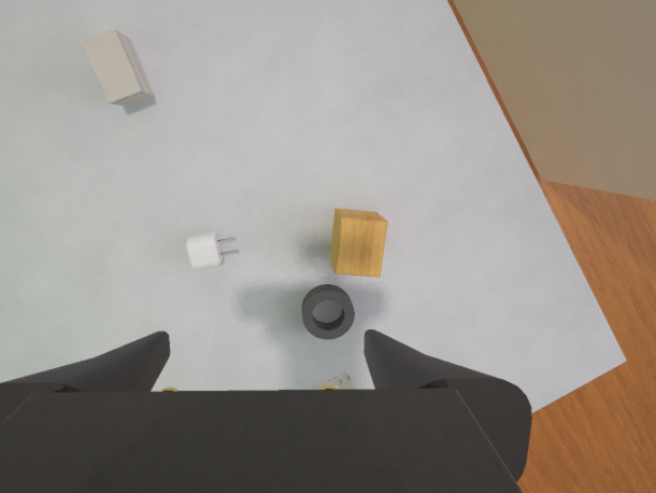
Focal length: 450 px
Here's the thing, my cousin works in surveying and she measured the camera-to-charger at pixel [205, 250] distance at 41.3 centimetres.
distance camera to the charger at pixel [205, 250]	41.3 centimetres
